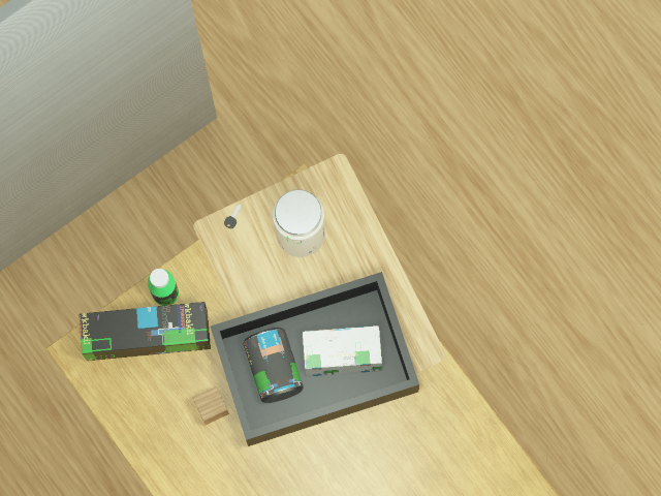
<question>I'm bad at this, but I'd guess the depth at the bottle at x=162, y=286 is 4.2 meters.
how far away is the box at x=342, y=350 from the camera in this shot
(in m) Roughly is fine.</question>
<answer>3.9 meters</answer>
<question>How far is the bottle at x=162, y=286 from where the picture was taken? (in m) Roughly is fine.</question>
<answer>3.8 meters</answer>
